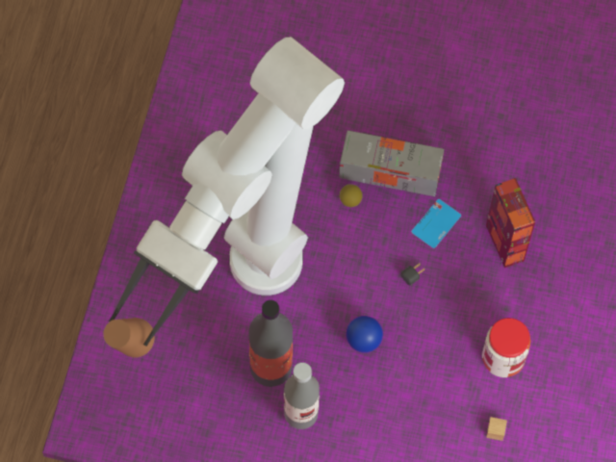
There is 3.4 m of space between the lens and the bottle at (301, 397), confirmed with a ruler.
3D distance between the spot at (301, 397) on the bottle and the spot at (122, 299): 0.3 m
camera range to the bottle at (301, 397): 3.4 m
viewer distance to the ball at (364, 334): 3.5 m
